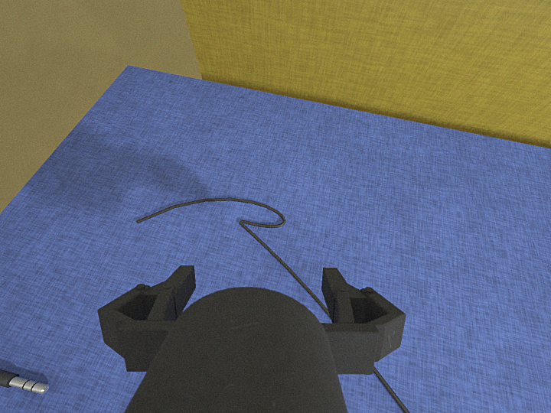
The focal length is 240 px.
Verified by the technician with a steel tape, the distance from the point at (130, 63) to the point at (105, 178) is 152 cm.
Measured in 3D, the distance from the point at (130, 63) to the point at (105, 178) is 152 cm.
